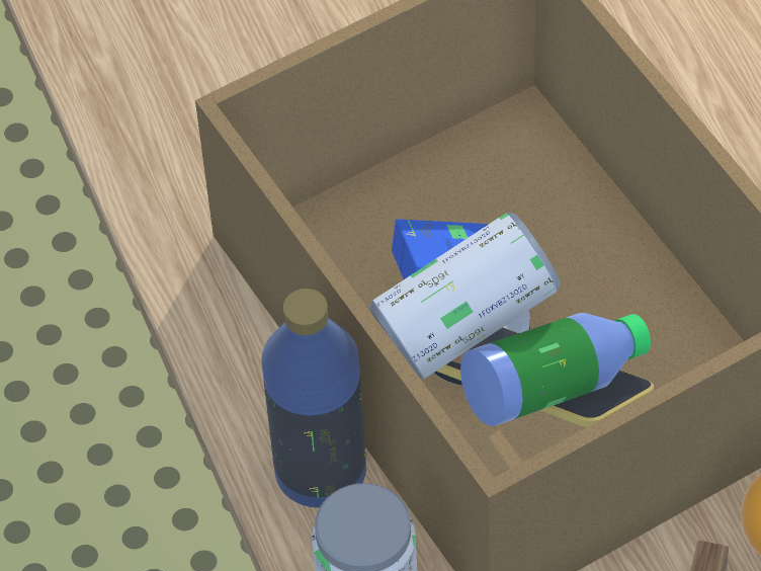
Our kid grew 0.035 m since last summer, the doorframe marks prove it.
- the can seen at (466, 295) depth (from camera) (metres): 2.18
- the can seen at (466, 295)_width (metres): 0.06
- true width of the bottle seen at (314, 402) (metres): 0.07
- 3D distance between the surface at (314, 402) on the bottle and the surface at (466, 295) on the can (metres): 0.13
